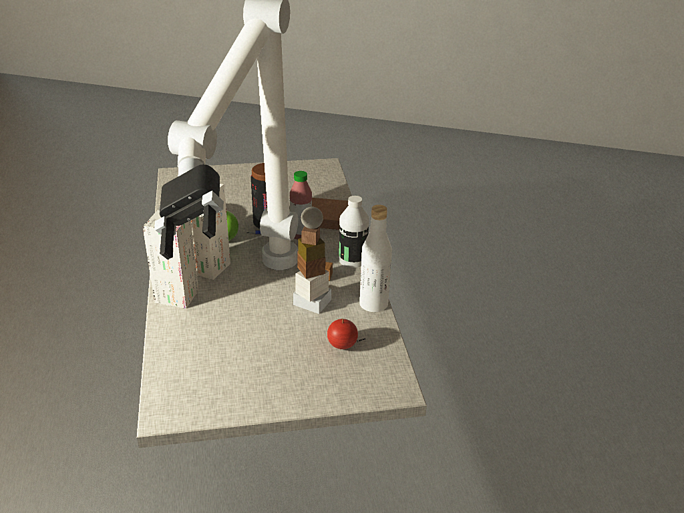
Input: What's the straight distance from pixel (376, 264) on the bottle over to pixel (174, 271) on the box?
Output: roughly 0.4 m
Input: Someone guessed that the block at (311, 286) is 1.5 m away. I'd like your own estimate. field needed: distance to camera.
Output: roughly 1.47 m
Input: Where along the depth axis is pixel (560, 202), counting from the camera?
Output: roughly 3.24 m
